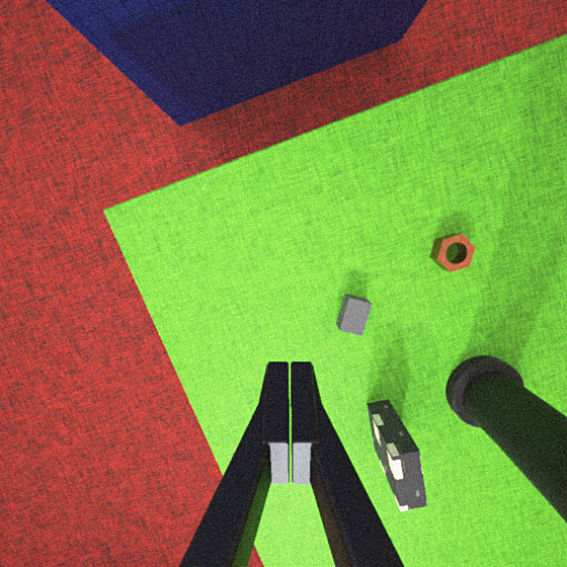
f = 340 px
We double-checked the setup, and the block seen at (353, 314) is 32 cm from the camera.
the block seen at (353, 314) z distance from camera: 32 cm.
